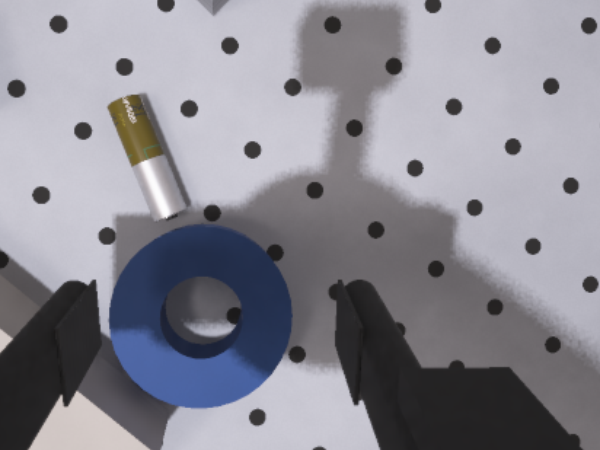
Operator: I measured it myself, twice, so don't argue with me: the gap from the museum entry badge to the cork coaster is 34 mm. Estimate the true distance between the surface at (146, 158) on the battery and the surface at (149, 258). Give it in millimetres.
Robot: 39
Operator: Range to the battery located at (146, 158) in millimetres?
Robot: 184
